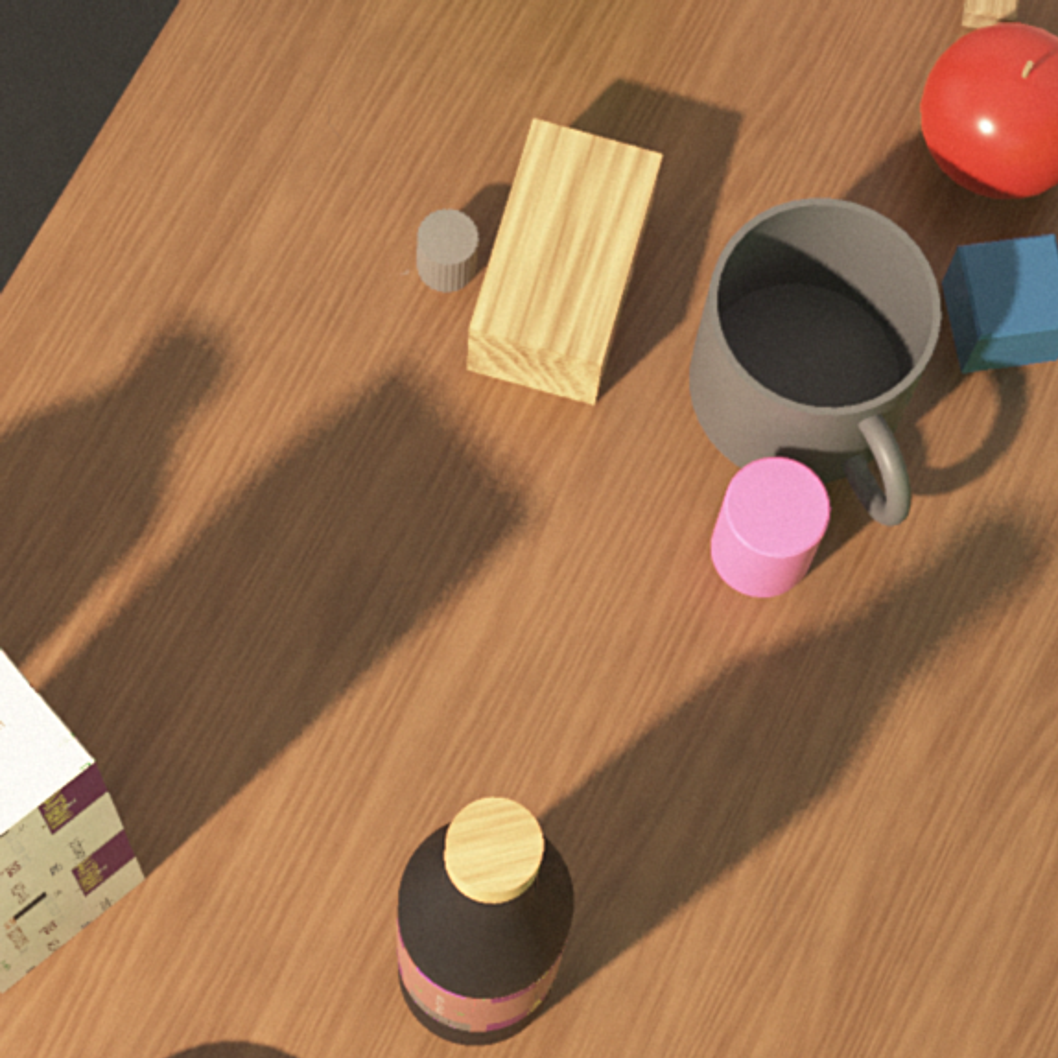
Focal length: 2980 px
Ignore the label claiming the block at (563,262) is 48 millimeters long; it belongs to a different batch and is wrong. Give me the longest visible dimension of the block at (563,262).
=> about 104 millimeters
